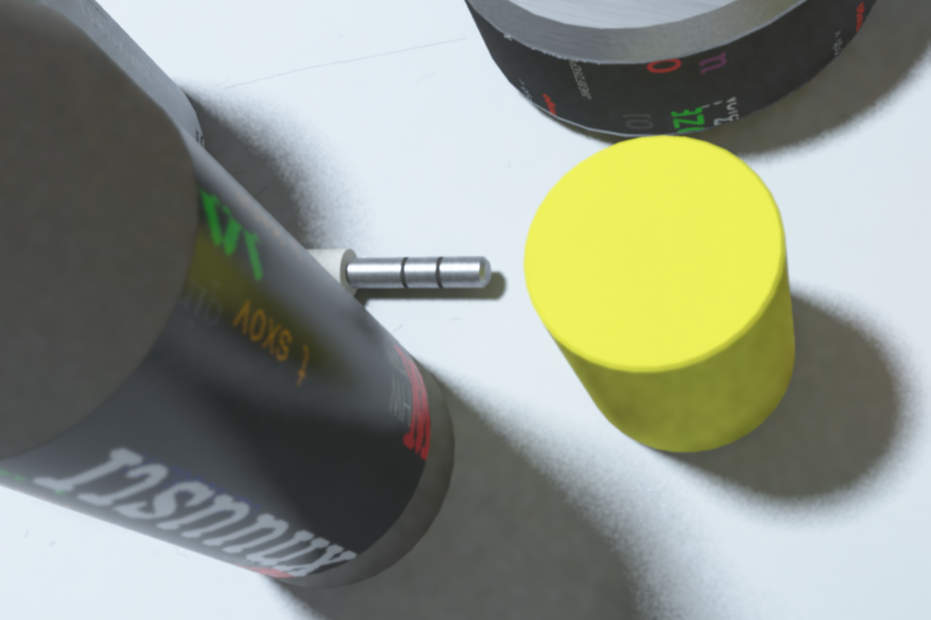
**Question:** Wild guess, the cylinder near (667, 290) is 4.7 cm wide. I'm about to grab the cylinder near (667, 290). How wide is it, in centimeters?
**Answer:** about 3.7 cm

